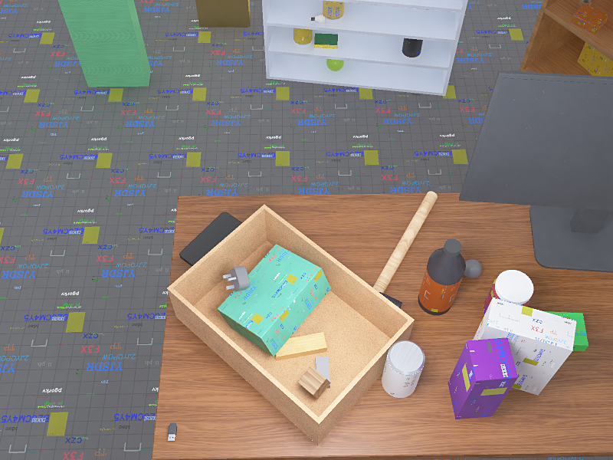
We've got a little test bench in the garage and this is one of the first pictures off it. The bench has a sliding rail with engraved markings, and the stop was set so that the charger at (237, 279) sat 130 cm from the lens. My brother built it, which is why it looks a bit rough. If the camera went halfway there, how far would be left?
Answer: 65 cm
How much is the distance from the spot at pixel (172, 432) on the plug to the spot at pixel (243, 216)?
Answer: approx. 47.9 cm
